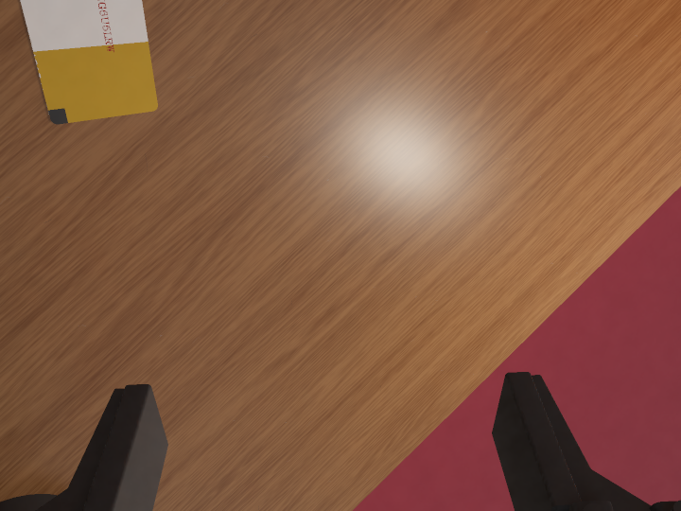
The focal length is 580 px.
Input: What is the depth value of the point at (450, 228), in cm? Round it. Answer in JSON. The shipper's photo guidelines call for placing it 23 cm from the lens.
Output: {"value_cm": 48}
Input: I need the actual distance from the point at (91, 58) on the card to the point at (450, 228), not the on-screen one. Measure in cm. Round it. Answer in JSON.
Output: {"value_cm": 30}
